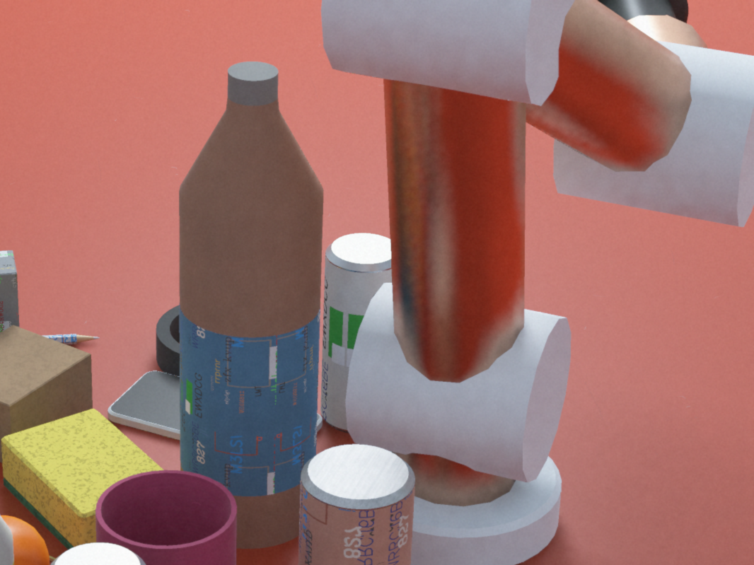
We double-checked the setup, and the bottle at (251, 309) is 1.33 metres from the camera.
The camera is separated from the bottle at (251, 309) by 1.33 metres.
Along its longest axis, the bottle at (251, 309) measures 0.32 metres.
